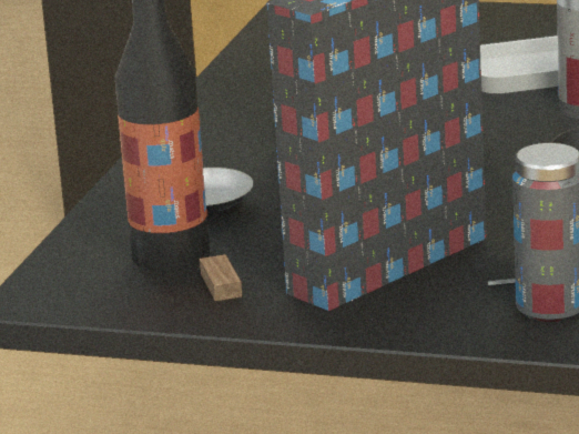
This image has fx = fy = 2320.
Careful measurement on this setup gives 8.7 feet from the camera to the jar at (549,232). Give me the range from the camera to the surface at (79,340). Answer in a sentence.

It's 9.1 feet away.

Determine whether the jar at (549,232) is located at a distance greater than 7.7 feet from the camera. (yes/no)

Yes.

